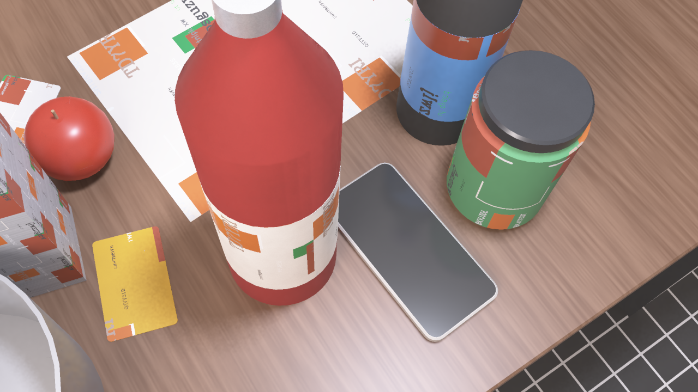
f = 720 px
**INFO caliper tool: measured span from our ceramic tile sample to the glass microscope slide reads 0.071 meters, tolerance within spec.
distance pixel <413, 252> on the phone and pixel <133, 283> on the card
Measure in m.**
0.224 meters

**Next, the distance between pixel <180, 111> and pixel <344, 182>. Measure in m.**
0.266 meters

